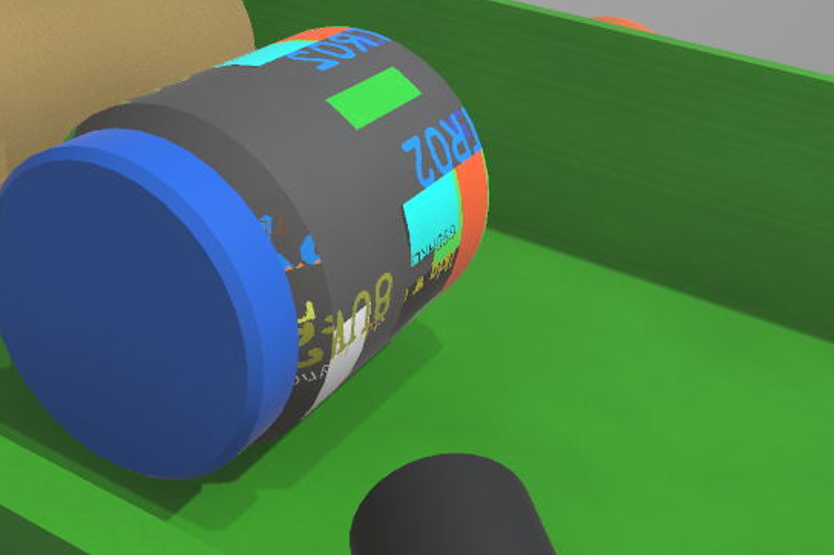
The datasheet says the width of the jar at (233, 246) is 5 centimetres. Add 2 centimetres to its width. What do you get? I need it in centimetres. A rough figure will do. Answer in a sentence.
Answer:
It works out to 7 centimetres.
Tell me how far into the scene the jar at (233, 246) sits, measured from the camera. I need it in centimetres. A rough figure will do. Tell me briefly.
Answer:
14 centimetres from the camera.
